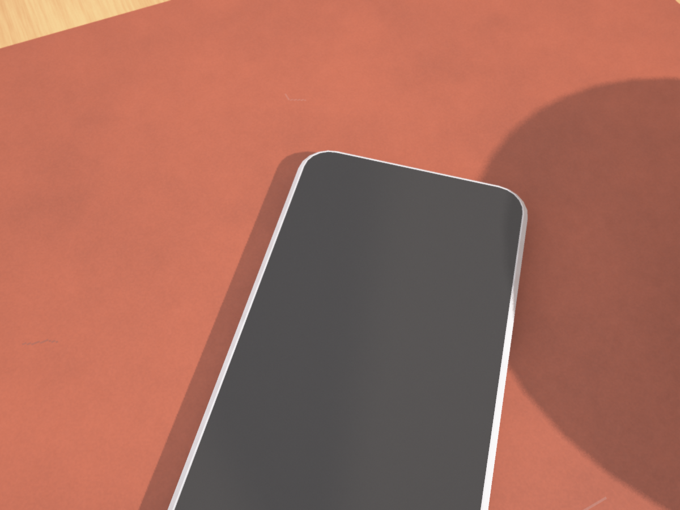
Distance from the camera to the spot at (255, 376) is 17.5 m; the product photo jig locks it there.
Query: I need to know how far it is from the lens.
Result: That 17.5 m doesn't fit this picture. I'd estimate 17.5 cm.
